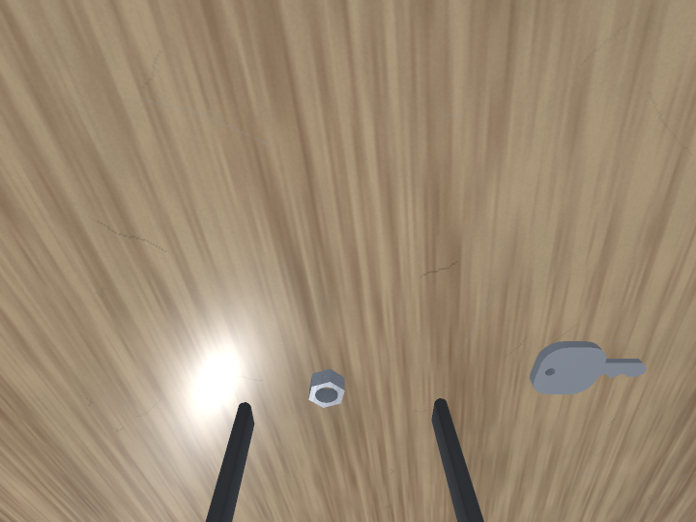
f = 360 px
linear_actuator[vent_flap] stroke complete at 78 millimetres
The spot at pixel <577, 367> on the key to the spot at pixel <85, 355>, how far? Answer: ~188 millimetres
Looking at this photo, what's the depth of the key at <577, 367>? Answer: Close to 143 millimetres.
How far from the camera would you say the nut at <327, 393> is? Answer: I'd say 146 millimetres.
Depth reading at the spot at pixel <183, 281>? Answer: Looks like 121 millimetres.
